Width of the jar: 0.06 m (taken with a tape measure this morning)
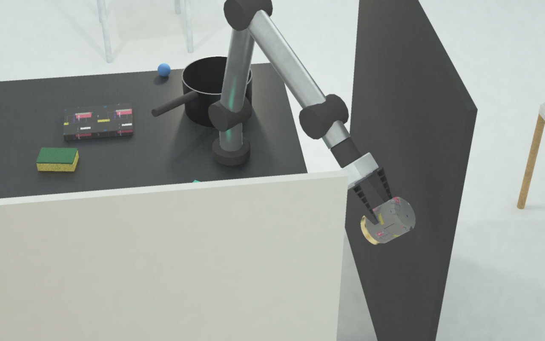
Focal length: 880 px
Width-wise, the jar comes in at 0.06 m.
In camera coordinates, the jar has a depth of 1.49 m.
